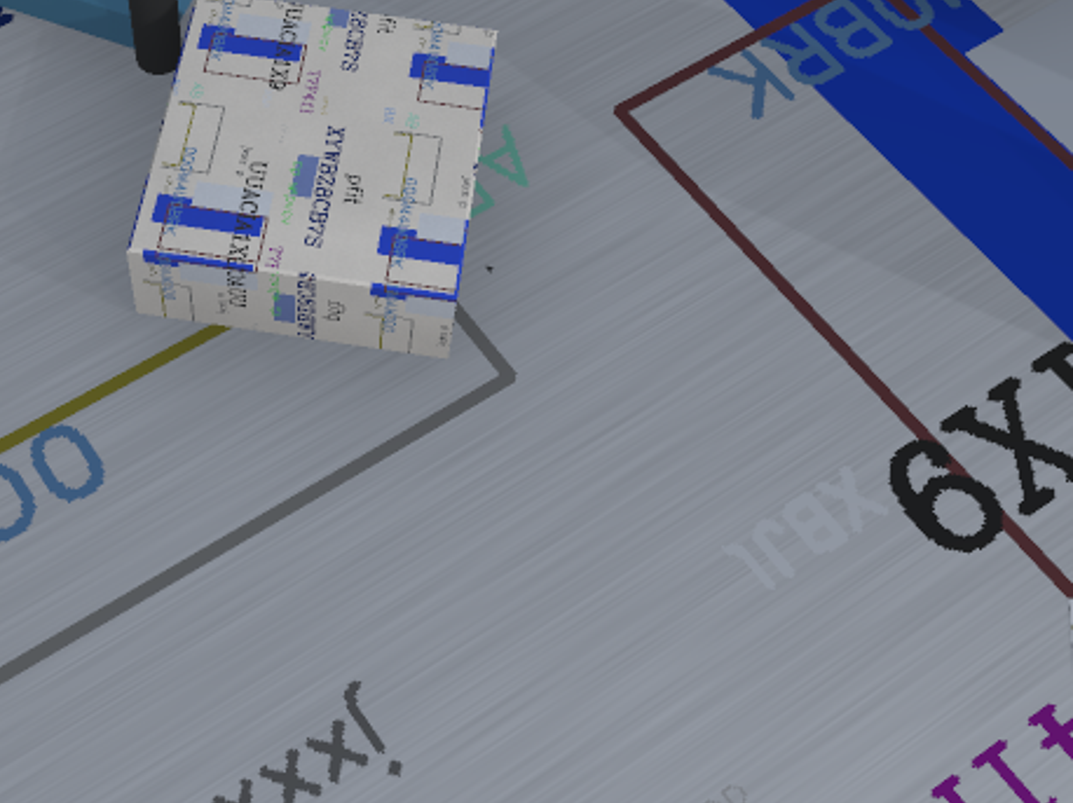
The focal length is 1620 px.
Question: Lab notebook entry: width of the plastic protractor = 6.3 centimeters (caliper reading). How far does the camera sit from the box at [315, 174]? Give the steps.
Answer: Actual size ≈ 7.7 cm
Edges: (154, 147), (472, 194)
Size in the image = √((472 - 154)² + (194 - 147)²) = 321 px
Depth = focal length · actual size / size in the image = 1620 · 7.7 / 321 = 38.9 cm
